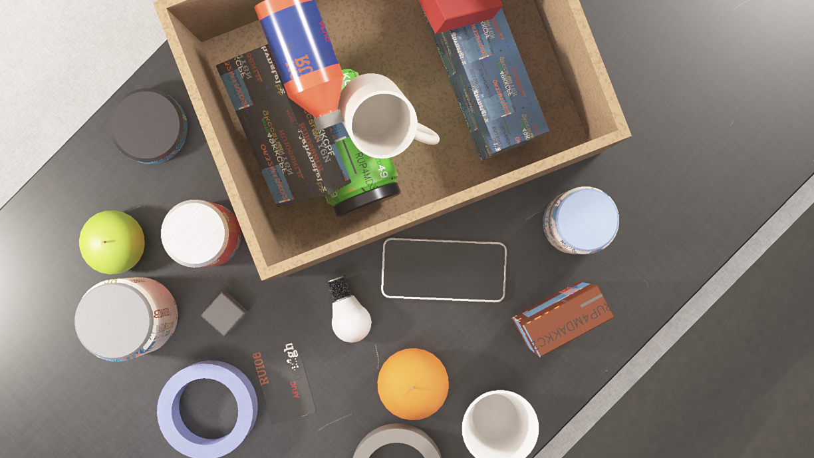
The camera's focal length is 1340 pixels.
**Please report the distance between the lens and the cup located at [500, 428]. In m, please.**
Approx. 1.56 m.

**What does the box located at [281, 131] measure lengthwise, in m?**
Approx. 0.17 m.

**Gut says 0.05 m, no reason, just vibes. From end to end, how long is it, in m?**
Approx. 0.17 m.

